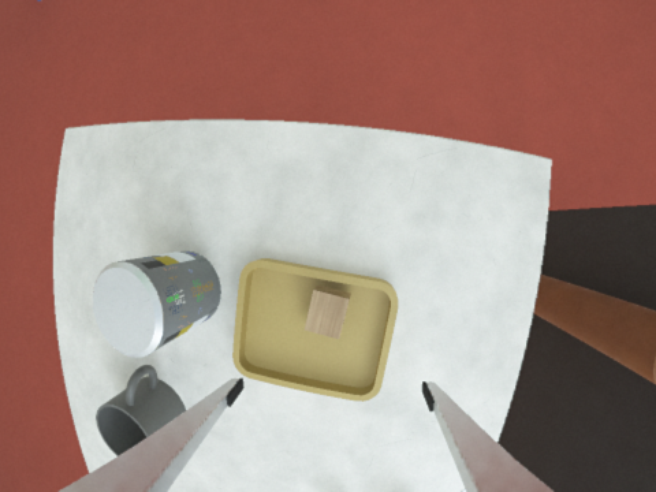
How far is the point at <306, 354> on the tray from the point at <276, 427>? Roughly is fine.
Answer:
About 10 cm.
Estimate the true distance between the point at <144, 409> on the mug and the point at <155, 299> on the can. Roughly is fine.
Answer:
About 16 cm.
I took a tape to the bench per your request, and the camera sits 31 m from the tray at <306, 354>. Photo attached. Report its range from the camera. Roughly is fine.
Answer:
I think there's been a mix-up: it looks like 31 cm, not 31 m.
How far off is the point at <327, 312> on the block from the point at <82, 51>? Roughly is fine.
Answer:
About 171 cm.
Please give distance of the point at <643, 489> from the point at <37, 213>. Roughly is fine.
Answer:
About 211 cm.
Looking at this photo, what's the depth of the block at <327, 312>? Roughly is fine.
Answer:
About 28 cm.
